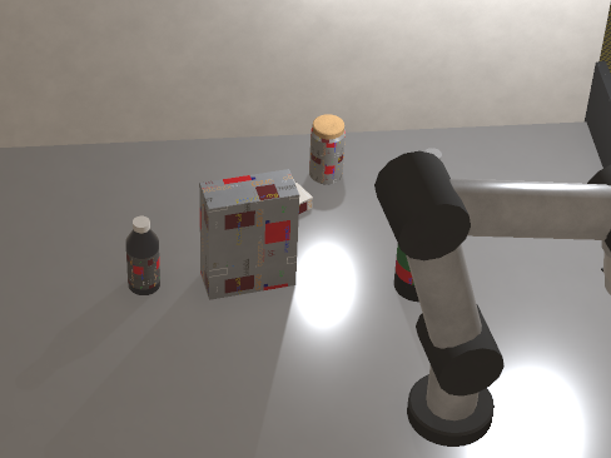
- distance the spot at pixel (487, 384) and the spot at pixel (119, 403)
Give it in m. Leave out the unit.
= 0.62
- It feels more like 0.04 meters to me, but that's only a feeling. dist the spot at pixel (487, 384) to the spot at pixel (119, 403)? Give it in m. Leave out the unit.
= 0.62
